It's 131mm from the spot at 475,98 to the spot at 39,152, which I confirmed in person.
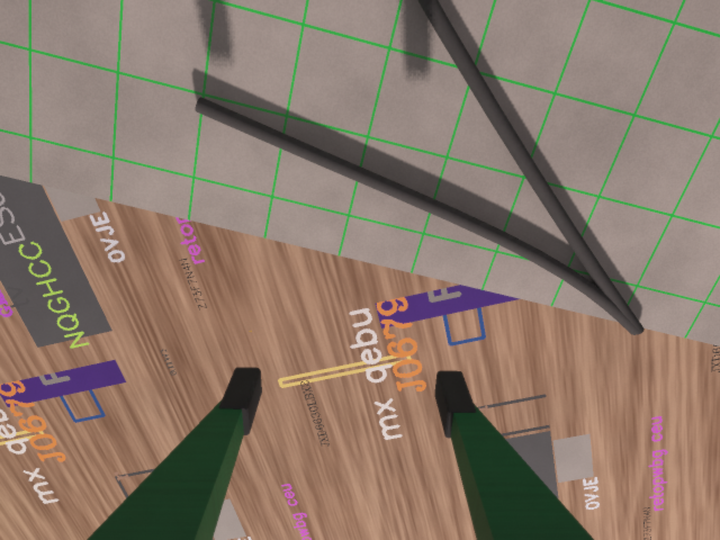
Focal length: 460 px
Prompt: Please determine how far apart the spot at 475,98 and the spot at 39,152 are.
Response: 131mm

